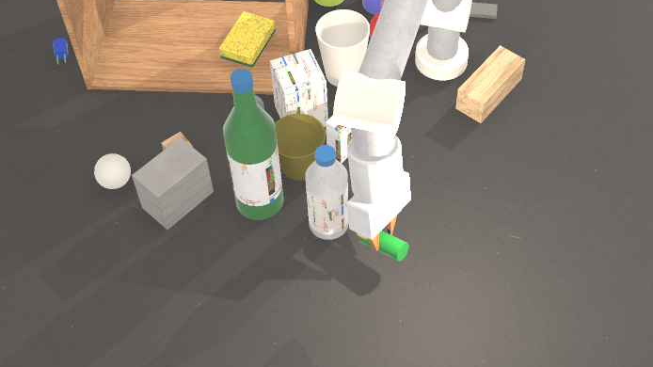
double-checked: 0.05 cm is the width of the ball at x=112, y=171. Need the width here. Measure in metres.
0.05 cm can't be right. It looks like about 0.05 m.
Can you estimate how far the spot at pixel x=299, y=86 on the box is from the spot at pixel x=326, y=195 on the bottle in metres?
0.22 m
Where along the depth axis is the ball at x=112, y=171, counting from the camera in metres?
1.53 m
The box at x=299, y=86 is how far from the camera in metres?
1.55 m
